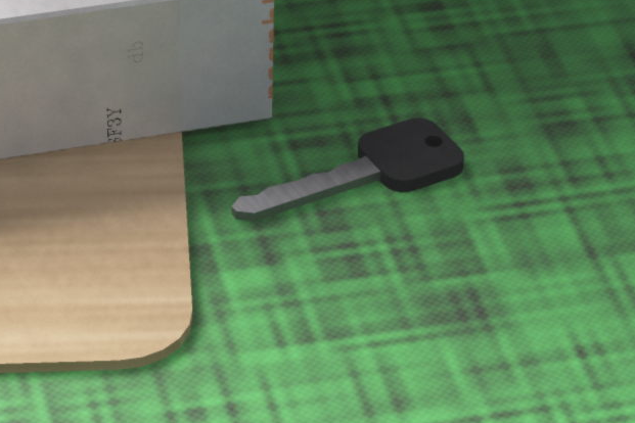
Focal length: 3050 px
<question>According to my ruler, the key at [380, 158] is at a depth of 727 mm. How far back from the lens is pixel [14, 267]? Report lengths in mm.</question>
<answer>~693 mm</answer>
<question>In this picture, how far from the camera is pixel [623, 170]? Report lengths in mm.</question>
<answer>~732 mm</answer>
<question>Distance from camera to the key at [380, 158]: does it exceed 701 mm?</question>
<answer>Yes</answer>
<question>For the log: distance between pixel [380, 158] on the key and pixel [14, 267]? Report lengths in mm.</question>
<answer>~94 mm</answer>
